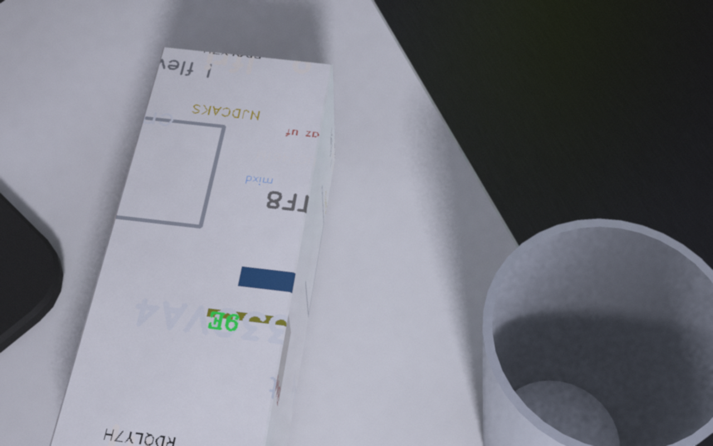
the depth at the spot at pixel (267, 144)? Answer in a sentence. Its depth is about 0.4 m.
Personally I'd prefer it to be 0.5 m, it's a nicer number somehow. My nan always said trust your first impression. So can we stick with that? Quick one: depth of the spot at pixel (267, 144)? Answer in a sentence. I'd say 0.4 m.
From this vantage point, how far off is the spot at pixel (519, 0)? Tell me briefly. 1.37 m.
